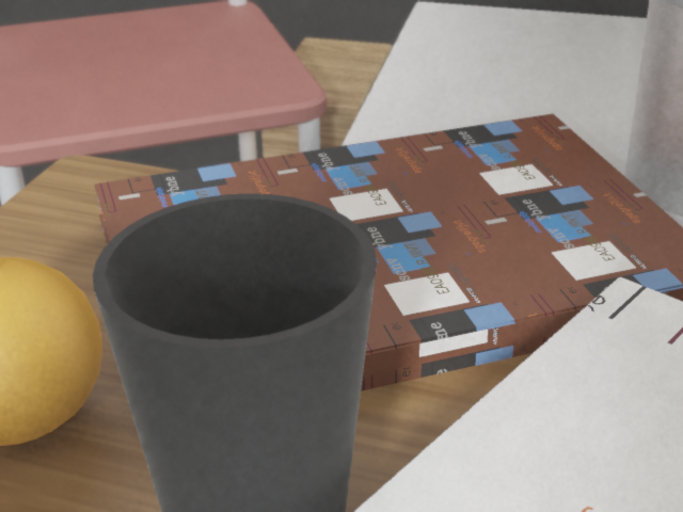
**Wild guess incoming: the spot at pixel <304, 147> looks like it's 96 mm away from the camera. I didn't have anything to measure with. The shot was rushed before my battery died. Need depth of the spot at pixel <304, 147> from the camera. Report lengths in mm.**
Approximately 1414 mm.

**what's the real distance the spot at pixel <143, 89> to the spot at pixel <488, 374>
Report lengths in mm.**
I get 1101 mm.

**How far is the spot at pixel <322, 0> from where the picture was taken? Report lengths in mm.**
3061 mm from the camera.

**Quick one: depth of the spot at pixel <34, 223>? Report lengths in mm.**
I'd say 490 mm.

